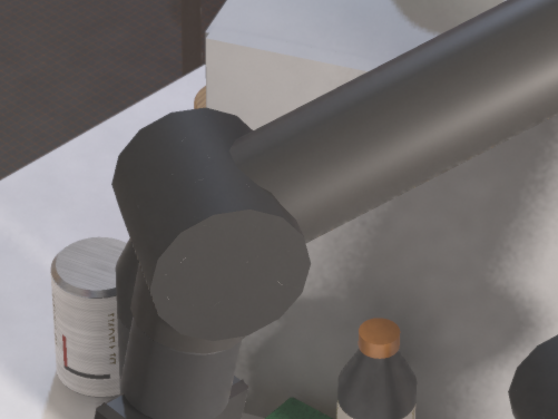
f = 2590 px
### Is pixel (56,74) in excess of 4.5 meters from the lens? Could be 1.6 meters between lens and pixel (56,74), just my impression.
no

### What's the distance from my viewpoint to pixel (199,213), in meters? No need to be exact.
approximately 1.5 meters

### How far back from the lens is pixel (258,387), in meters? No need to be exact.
approximately 2 meters

